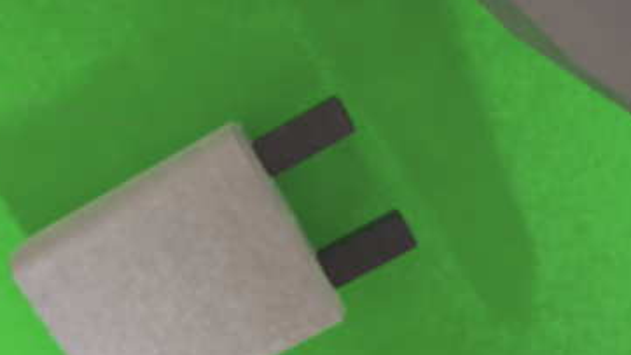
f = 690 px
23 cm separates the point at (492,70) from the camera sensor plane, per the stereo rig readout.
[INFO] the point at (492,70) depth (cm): 23
